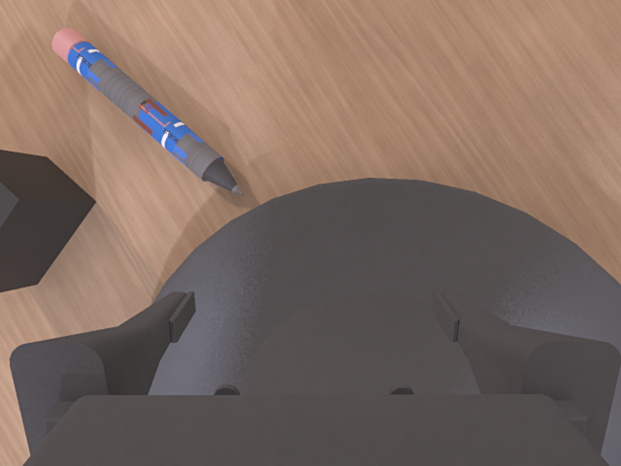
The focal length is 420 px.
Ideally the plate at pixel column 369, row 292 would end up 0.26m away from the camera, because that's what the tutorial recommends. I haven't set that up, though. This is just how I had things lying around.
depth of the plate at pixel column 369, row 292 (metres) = 0.21
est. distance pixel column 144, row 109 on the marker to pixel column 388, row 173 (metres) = 0.13
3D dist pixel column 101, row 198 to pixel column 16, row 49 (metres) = 0.1
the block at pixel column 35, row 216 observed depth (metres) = 0.21
